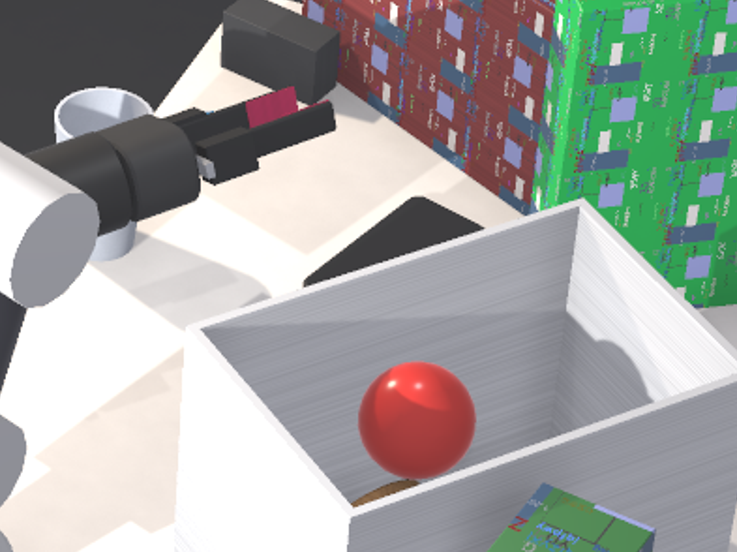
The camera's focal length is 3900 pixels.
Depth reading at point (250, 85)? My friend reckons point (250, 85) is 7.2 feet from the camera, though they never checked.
9.9 feet
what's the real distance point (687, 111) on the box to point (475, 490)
1.5 feet
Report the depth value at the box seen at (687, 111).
8.9 feet
